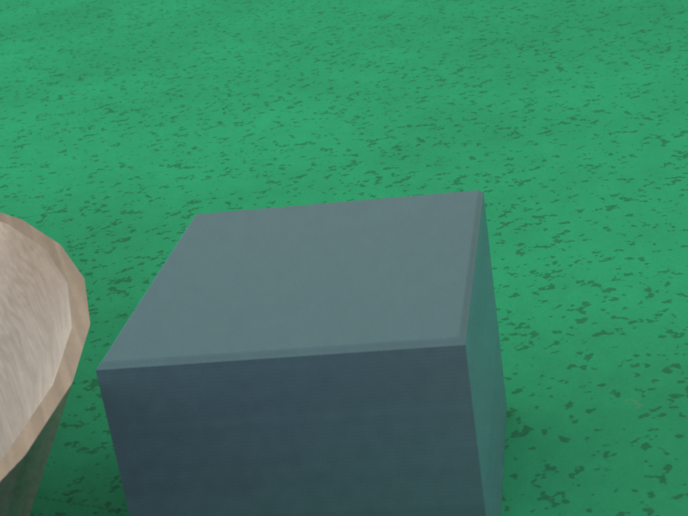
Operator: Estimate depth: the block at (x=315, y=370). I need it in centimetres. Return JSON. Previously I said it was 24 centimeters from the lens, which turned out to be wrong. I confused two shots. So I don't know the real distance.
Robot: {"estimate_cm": 20.3}
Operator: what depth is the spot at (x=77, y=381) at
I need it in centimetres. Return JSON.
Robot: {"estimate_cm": 31.3}
